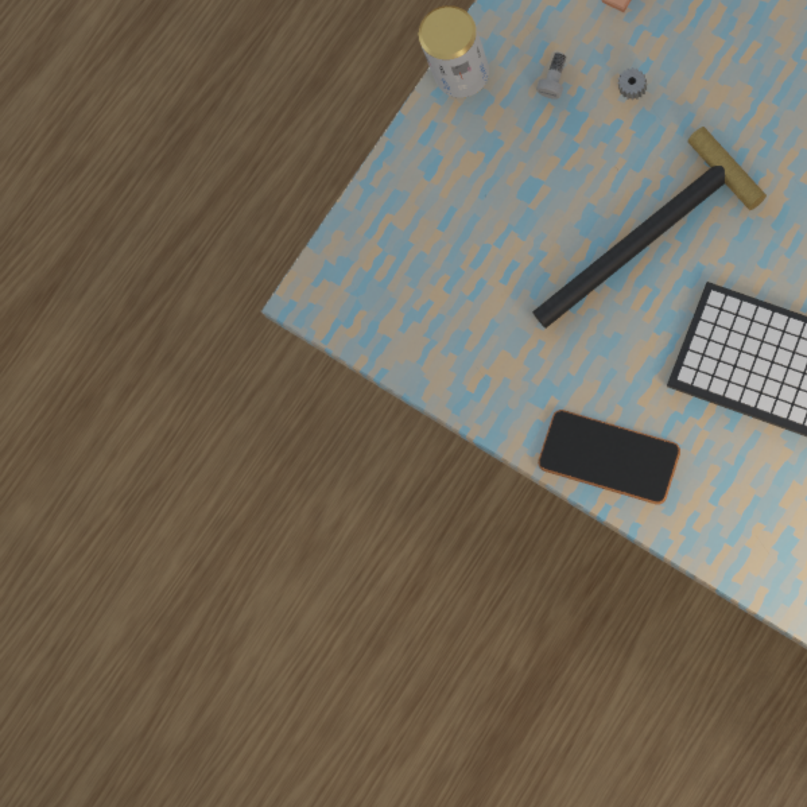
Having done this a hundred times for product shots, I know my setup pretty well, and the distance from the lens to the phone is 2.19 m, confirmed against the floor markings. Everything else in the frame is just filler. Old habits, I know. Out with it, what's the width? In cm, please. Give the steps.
Depth ~ 219.0 cm (as stated)
Edges: (600, 486), (618, 425)
Apparent size = sqrt((618 - 600)**2 + (486 - 425)**2) = 64 px
Focal length ~ 1950 px
Actual size = depth * apparent size / focal length = 219.0 * 64 / 1950 = 7.2 cm
